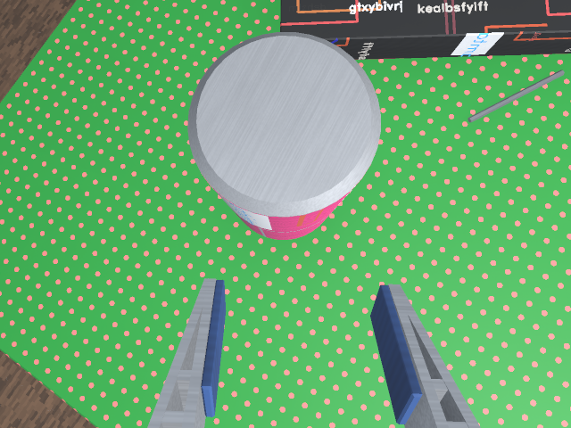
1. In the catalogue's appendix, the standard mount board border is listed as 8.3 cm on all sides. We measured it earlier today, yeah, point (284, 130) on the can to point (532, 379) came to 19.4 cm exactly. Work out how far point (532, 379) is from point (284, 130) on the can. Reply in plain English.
The answer is 19.4 cm.
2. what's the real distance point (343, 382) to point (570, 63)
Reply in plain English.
It comes to 22 cm.
